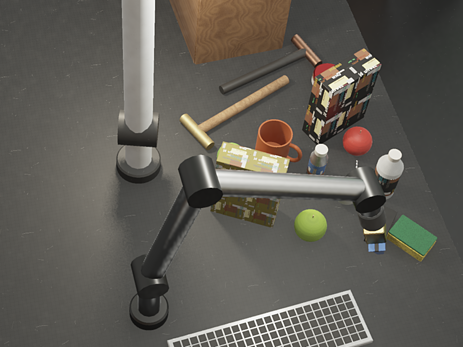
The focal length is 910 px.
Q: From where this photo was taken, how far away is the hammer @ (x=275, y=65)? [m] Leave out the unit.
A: 2.42
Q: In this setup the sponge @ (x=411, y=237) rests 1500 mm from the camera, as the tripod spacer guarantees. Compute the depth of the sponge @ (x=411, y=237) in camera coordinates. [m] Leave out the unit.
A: 1.5
